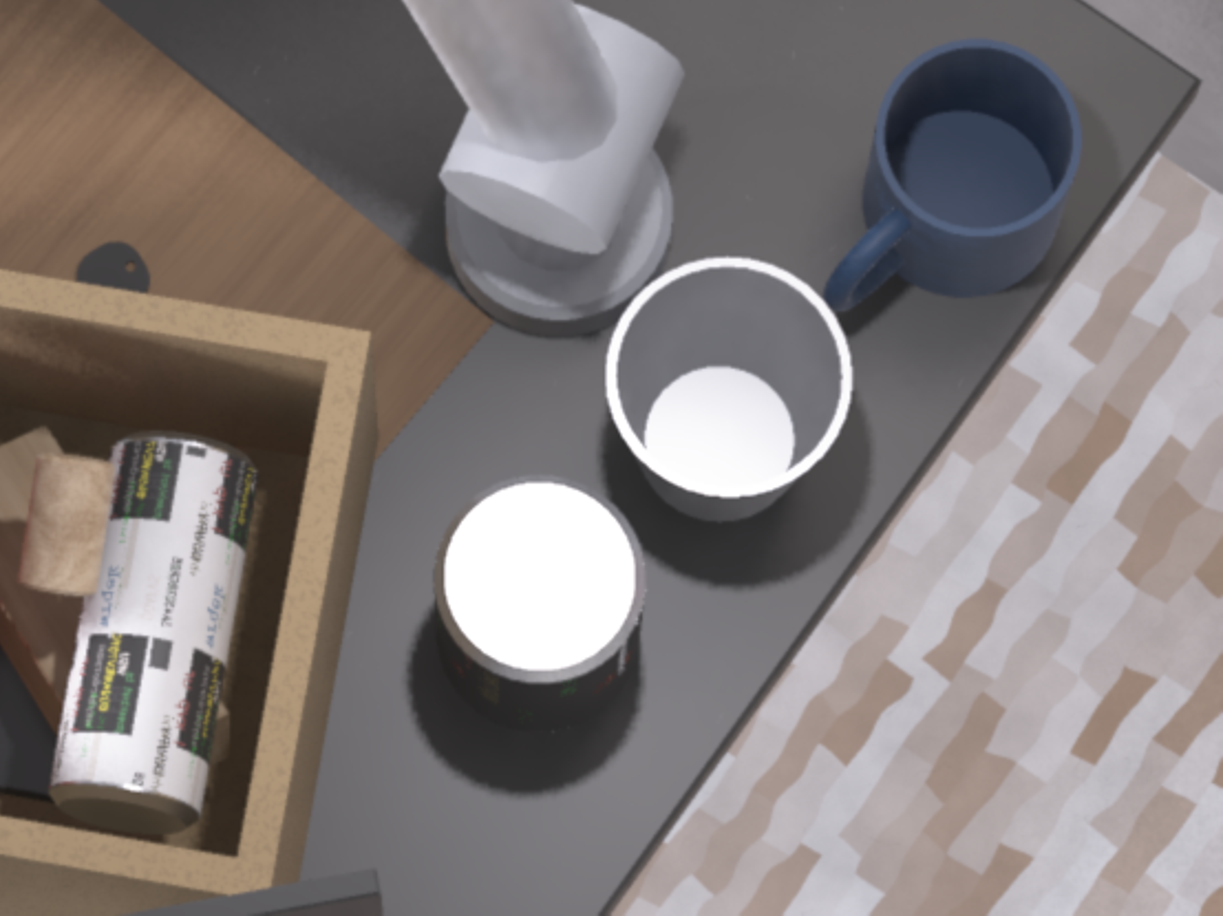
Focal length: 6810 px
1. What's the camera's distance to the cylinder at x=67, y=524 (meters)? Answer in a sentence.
The z-distance from the camera to the cylinder at x=67, y=524 is 2.36 m.
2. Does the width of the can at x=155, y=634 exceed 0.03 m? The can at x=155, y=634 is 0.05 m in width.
Yes.
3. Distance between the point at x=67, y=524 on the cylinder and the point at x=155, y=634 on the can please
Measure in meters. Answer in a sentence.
The 3D distance between the point at x=67, y=524 on the cylinder and the point at x=155, y=634 on the can comes to 0.05 m.
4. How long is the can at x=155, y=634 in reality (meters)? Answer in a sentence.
Along its longest axis, the can at x=155, y=634 measures 0.13 m.
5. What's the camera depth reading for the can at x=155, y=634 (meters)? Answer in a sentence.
The can at x=155, y=634 sits 2.26 m from the camera.
